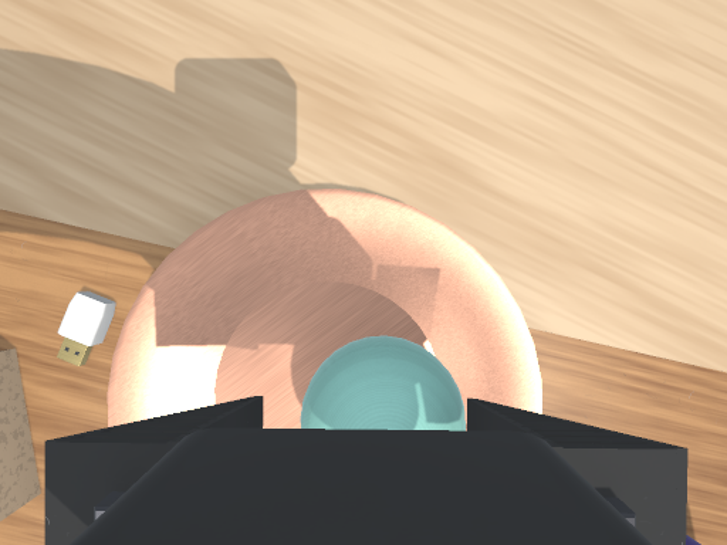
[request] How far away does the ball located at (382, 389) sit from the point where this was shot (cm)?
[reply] Roughly 14 centimetres from the viewpoint.
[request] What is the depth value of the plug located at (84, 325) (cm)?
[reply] It's 19.4 centimetres away.
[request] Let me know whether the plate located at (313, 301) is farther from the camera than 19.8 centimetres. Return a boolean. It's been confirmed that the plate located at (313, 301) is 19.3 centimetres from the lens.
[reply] false
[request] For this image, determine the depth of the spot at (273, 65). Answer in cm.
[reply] 19.7 centimetres from the camera.
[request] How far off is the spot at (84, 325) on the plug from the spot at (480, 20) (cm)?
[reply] Straight line: 23.7 centimetres.
